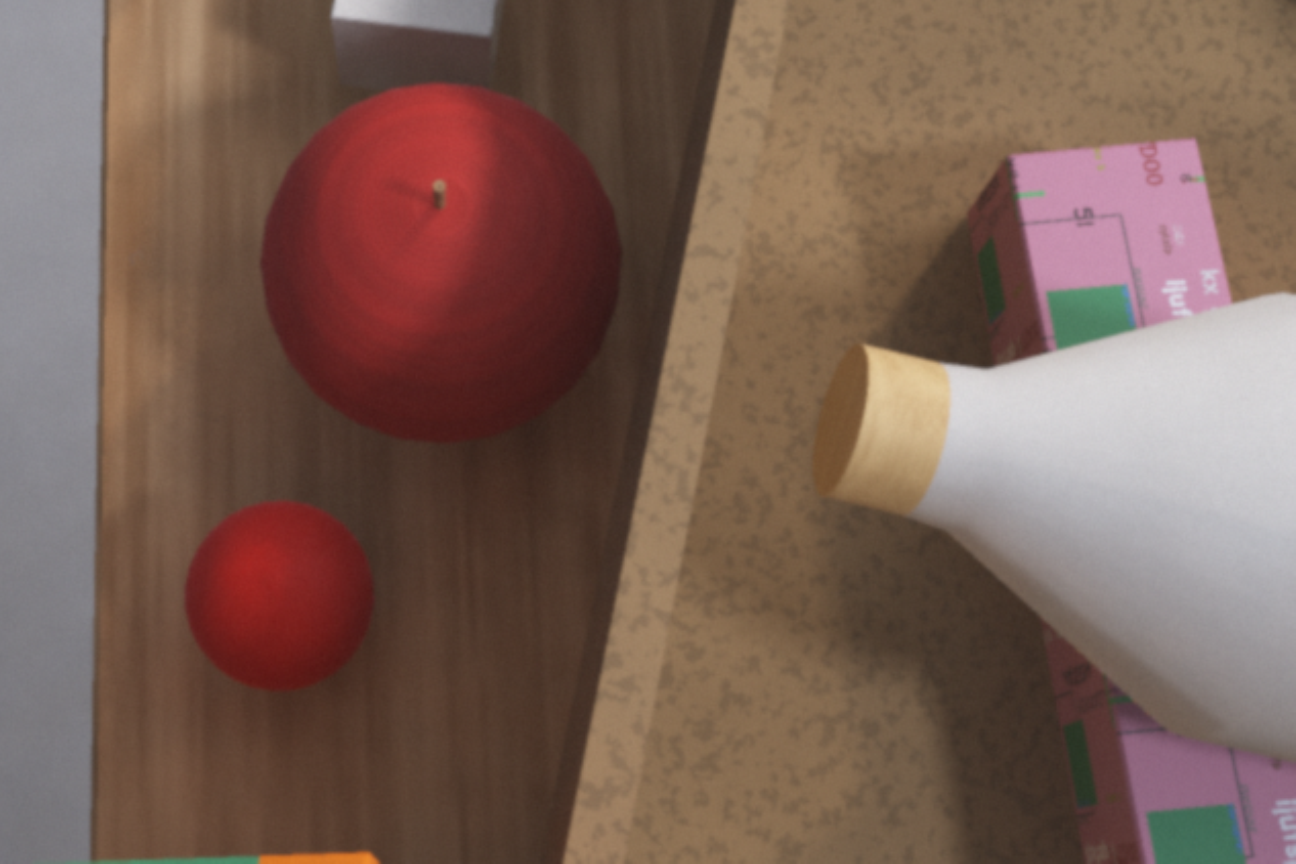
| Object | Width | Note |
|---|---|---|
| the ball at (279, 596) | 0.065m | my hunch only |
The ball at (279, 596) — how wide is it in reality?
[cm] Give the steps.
Depth: about 42.8 cm
Opposite edges: (185, 596), (373, 596)
Size in the image = 373 - 185 = 188 px
Focal length: about 1940 px
Actual size = depth * size in the image / focal length = 42.8 * 188 / 1940 = 4.1 cm
